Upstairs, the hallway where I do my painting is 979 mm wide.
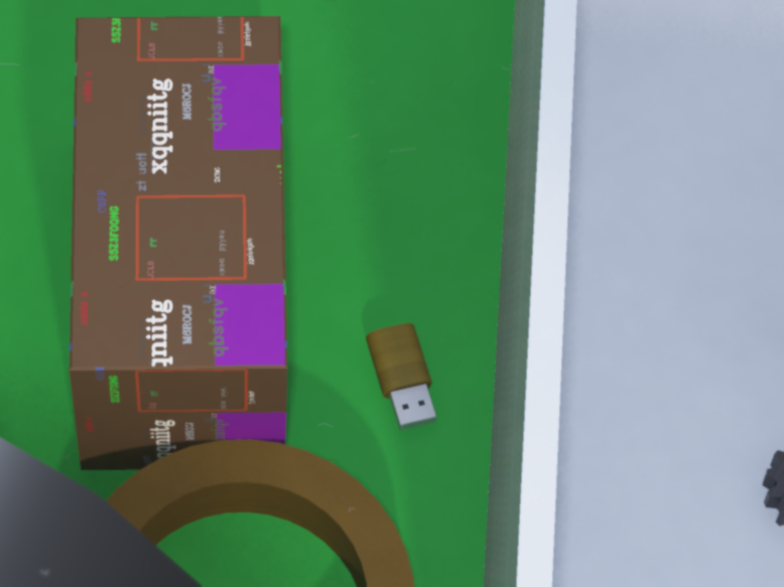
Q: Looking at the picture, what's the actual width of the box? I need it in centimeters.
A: 6.4 centimetres
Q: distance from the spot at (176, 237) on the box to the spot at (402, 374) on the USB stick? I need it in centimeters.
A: approx 9.8 centimetres
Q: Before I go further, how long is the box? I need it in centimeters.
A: 13.5 centimetres or so.
